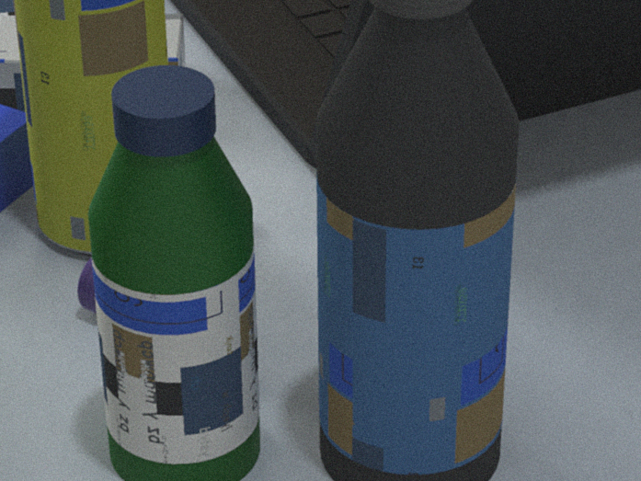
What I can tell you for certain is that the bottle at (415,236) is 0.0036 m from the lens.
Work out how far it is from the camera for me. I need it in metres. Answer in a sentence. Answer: It looks closer to 0.584 m, so I'd double-check that 0.0036 m.
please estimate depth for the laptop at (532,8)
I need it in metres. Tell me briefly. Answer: 0.762 m from the camera.
